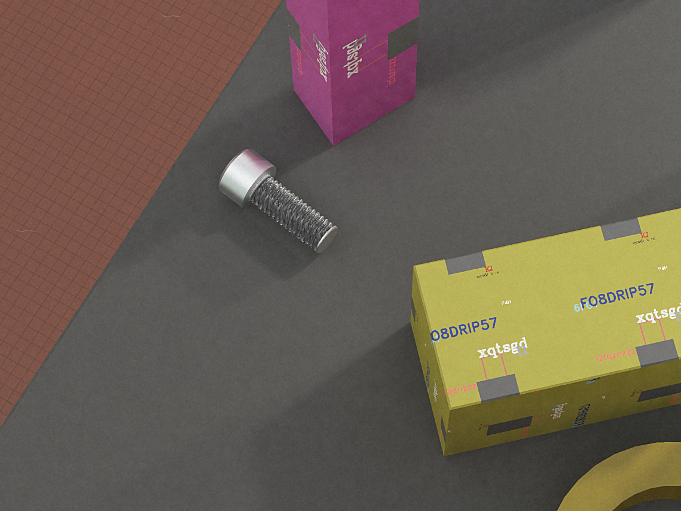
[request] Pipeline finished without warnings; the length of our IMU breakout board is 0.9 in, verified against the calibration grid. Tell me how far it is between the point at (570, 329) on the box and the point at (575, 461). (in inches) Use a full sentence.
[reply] The 3D distance between the point at (570, 329) on the box and the point at (575, 461) comes to 3.4 in.
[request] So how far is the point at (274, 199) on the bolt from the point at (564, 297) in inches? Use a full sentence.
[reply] The straight-line distance between the point at (274, 199) on the bolt and the point at (564, 297) is 6.1 in.
